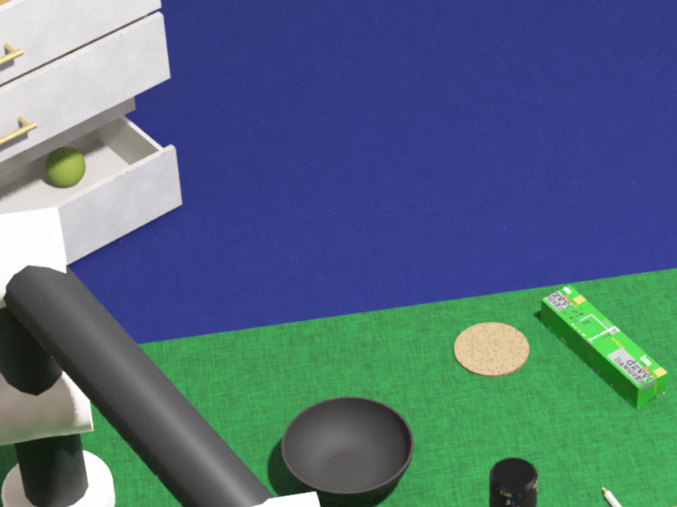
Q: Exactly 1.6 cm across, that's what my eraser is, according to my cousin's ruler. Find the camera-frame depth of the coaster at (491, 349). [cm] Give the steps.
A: Real size ≈ 9.2 cm
Opposite edges: (454, 349), (528, 349)
Size in the image = 528 − 454 = 74 px
Focal length ≈ 2230 px
Distance = focal length × real size ÷ size in the image = 2230 × 9.2 ÷ 74 = 277.2 cm
